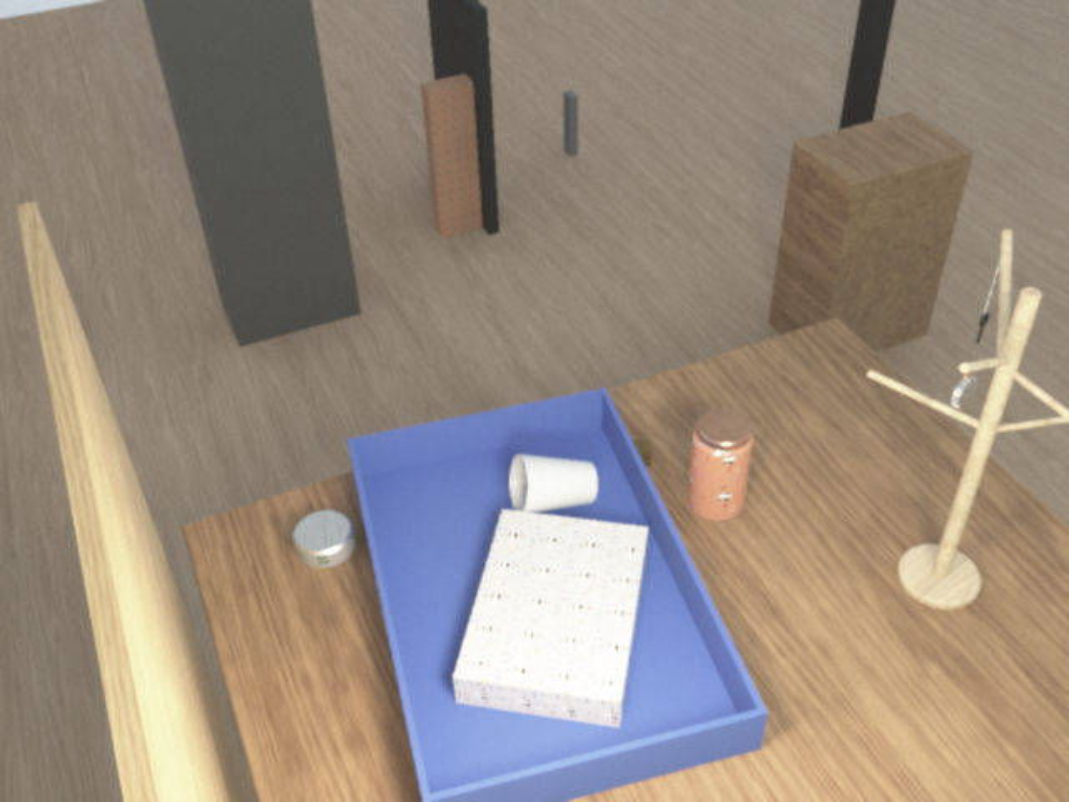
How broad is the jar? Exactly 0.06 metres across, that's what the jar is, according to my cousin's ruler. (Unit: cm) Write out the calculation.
True size = 6.0 cm, as given
No estimate is needed, so the answer is 6.0 cm.
